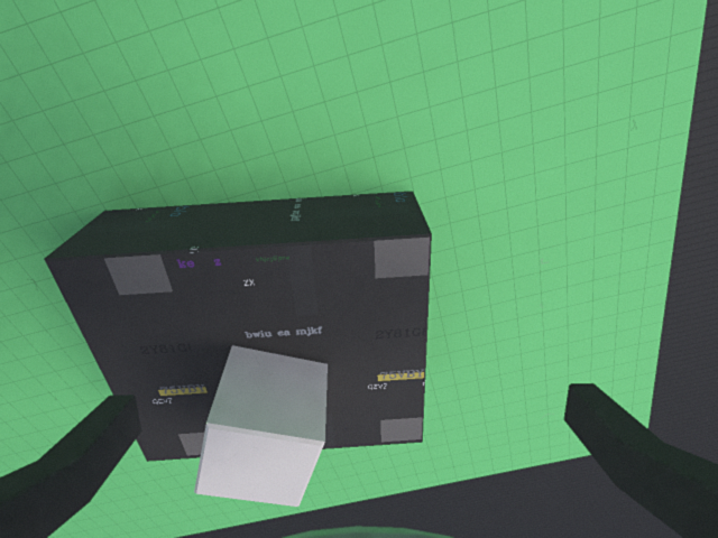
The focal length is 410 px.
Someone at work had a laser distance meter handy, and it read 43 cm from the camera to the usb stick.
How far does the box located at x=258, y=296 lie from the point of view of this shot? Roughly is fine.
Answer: ~14 cm
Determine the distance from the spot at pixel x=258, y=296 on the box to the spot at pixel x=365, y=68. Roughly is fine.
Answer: ~8 cm
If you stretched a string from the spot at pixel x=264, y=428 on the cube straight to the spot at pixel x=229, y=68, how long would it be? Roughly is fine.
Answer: ~12 cm
